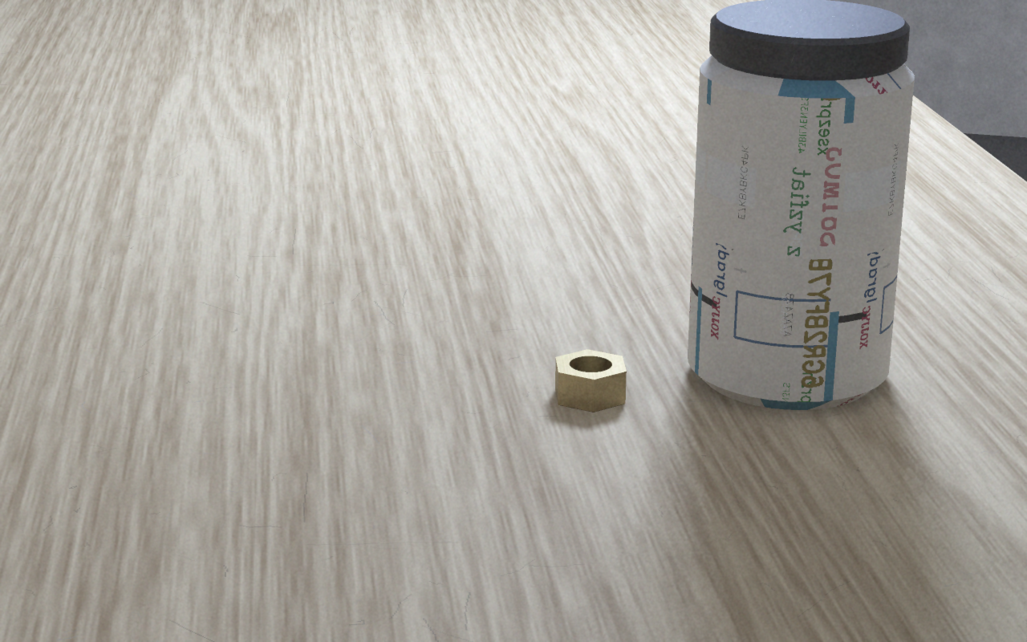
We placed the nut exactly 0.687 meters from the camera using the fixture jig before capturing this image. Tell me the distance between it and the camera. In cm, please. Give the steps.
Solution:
Depth = 68.7 cm (from the question)
No estimate is needed, so the answer is 68.7 cm.
